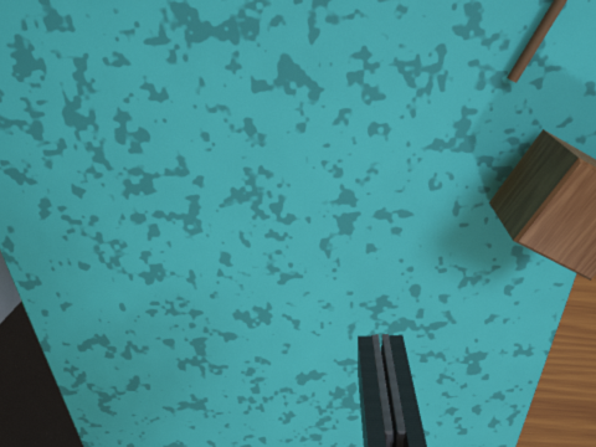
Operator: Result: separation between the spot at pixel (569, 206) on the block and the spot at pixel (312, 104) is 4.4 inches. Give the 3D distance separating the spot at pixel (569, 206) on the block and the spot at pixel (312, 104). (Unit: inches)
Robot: 4.4
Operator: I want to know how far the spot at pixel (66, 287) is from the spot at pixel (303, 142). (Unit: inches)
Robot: 5.8
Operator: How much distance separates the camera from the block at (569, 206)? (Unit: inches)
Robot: 7.7
